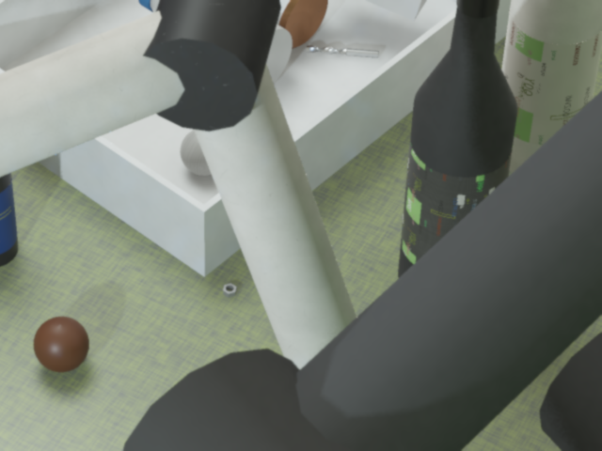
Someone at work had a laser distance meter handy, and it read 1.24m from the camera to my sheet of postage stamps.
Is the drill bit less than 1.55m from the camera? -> No
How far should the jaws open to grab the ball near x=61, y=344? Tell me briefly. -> Roughly 0.04m.
